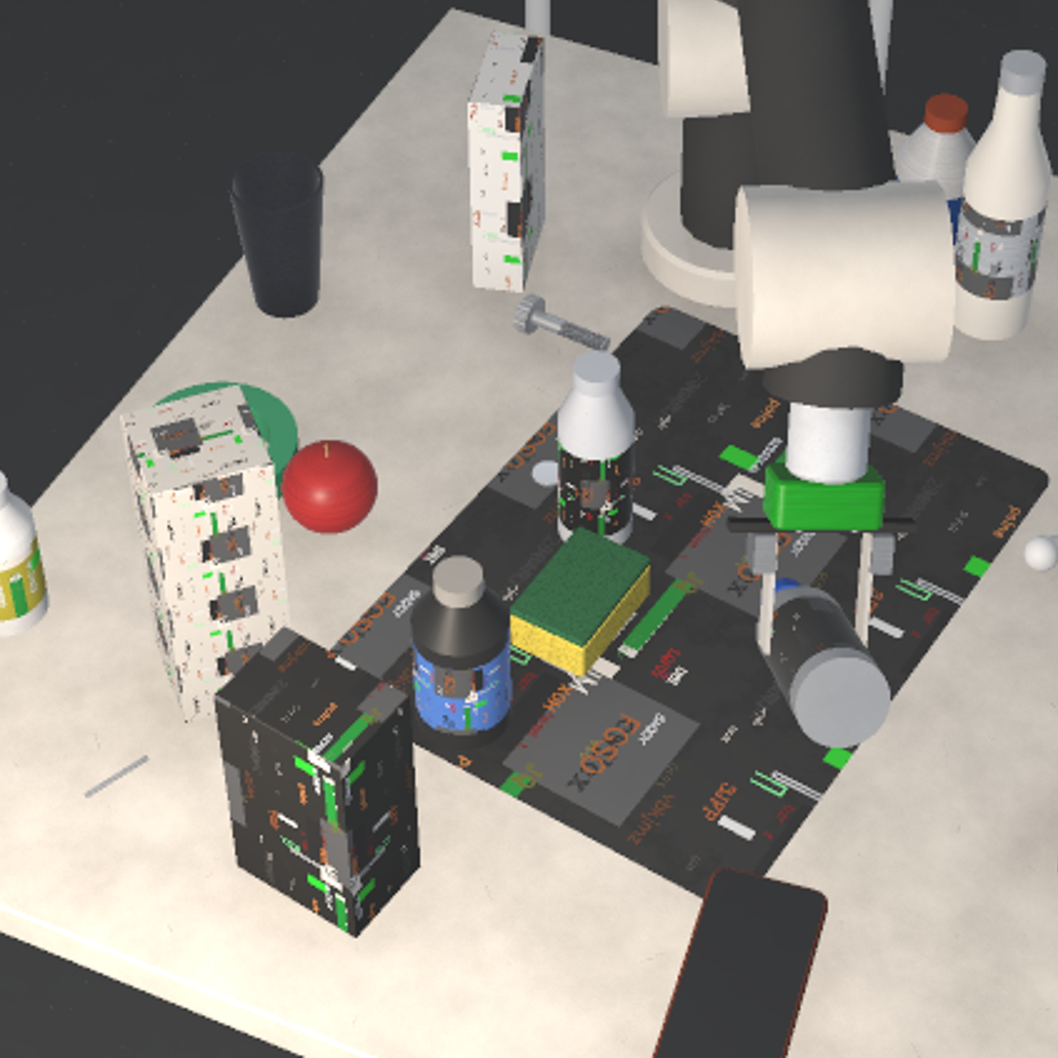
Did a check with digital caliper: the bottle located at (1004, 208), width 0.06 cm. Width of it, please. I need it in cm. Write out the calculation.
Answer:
0.06 cm can't be right, so I'll go by the picture.
Depth: about 185.6 cm
Endpoints: (963, 189), (1047, 200)
Span in pixels = sqrt((1047 - 963)^2 + (200 - 189)^2) = 85 px
Focal length: about 2640 px
True span = depth * span in pixels / focal length = 185.6 * 85 / 2640 = 6.0 cm
